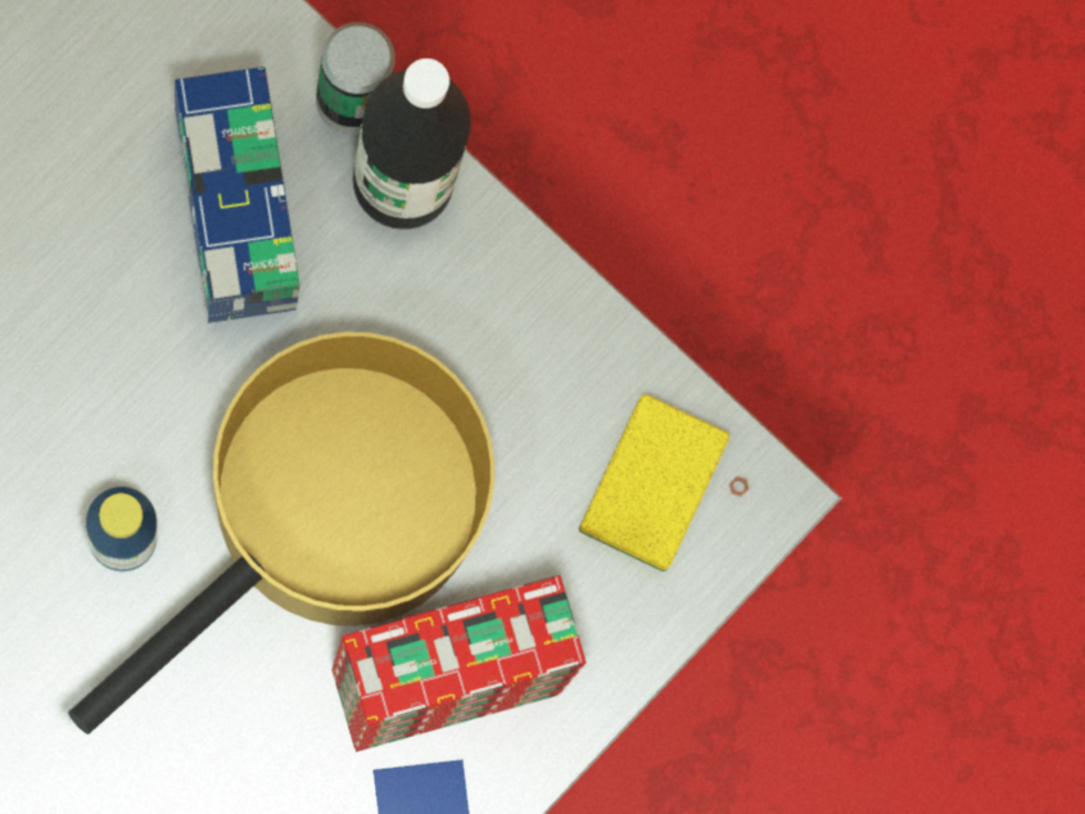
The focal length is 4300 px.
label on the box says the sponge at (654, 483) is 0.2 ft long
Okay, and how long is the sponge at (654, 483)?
0.2 ft.
